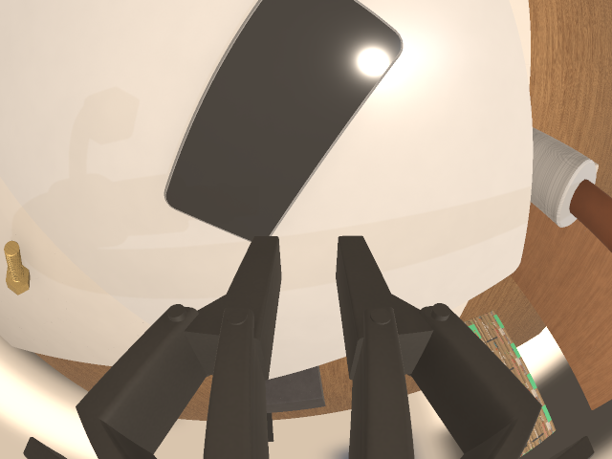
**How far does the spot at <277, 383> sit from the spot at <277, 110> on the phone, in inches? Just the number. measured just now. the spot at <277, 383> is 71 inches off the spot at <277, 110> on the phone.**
71

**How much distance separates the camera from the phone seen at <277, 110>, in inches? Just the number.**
6

